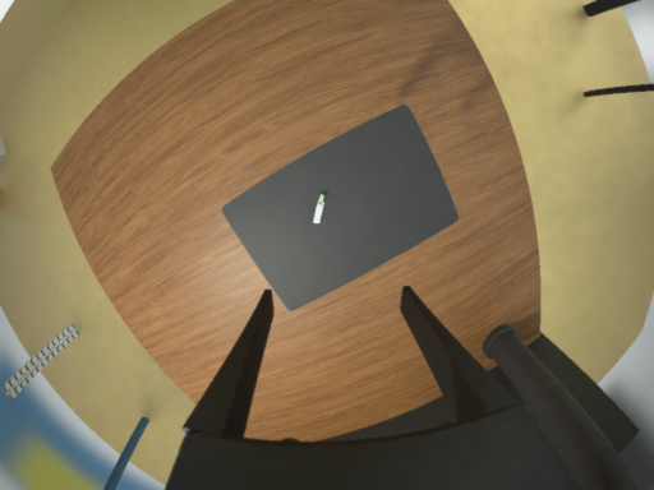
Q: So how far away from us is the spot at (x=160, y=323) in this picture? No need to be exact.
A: 44 cm
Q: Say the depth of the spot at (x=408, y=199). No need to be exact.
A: 39 cm
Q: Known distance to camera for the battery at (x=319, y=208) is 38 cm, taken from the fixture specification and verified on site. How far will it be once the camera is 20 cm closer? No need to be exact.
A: 18 cm
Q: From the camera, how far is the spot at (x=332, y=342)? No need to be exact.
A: 46 cm
